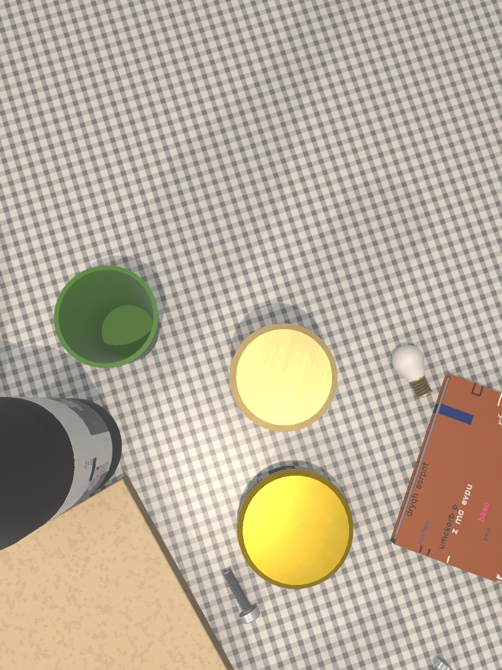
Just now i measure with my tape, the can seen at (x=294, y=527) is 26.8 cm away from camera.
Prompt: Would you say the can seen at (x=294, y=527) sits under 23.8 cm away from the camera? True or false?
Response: False.

